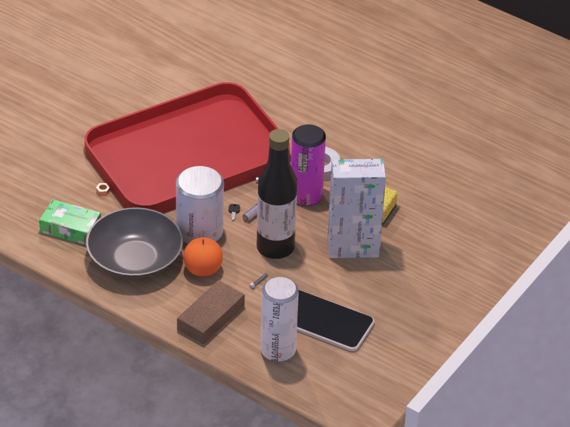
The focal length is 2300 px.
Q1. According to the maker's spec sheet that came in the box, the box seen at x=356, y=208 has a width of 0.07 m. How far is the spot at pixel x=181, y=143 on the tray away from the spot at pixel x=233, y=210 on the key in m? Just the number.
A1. 0.15

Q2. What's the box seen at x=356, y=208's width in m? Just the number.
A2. 0.07

